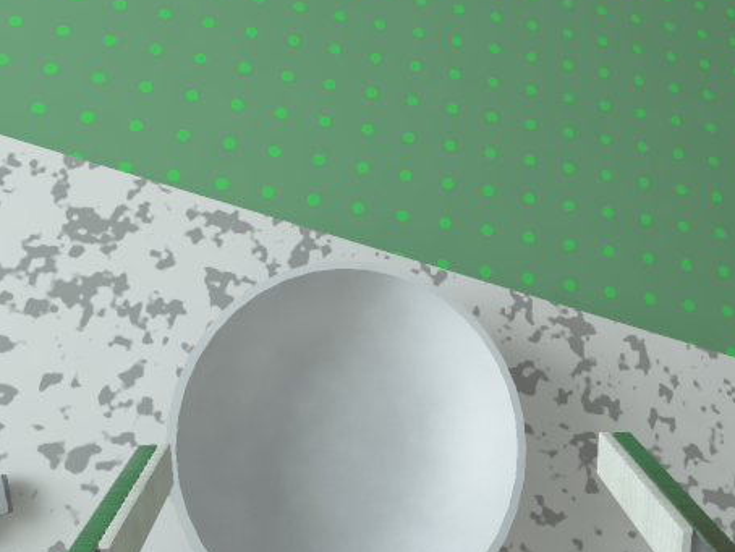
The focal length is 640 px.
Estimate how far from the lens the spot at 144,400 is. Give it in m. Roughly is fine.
About 0.22 m.
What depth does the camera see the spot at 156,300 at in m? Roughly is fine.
About 0.23 m.
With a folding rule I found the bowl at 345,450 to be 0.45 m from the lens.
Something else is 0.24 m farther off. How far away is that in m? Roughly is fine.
0.69 m.
